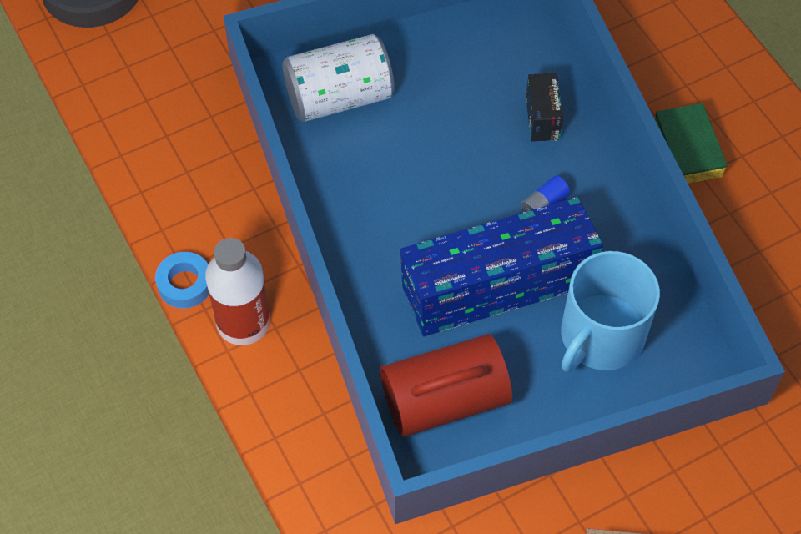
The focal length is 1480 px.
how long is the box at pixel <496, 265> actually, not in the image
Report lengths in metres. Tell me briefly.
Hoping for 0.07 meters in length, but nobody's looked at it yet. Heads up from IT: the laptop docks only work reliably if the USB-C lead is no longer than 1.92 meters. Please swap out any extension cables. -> My estimate is 0.21 meters.
